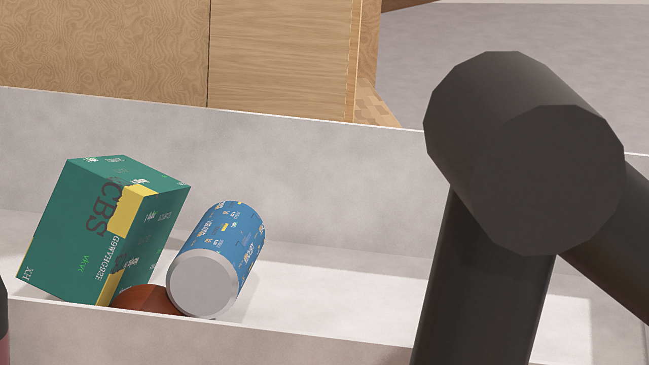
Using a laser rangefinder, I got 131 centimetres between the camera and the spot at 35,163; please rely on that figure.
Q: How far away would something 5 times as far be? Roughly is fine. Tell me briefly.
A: That would be 655 centimetres.
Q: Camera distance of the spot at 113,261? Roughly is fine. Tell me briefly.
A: The depth is 104 centimetres.
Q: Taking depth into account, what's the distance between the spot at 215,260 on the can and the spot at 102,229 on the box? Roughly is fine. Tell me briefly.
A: It comes to 8 centimetres.
